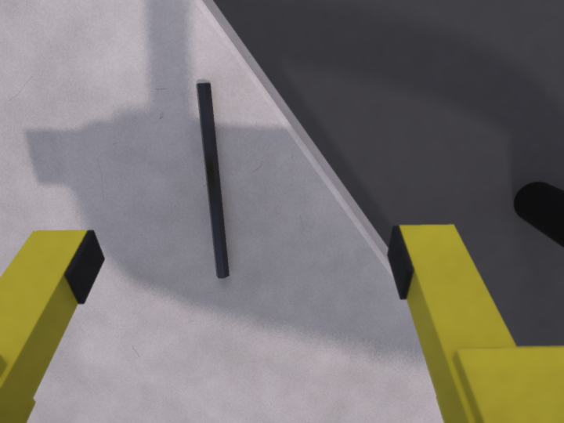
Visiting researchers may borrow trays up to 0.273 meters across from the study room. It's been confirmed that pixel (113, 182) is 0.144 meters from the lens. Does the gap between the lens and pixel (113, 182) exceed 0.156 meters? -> no
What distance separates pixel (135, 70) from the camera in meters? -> 0.132 meters
